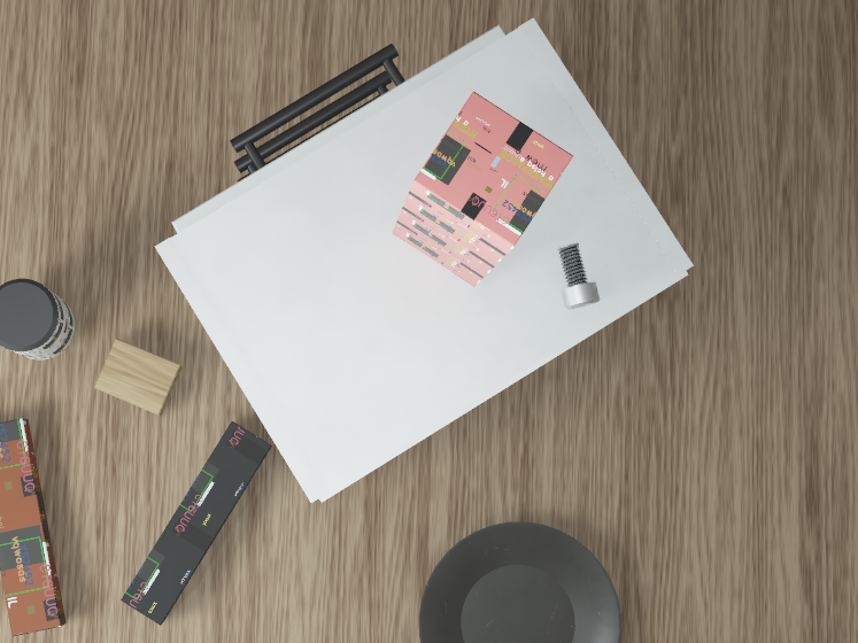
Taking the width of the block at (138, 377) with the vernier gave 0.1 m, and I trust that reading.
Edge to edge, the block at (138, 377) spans 0.1 m.
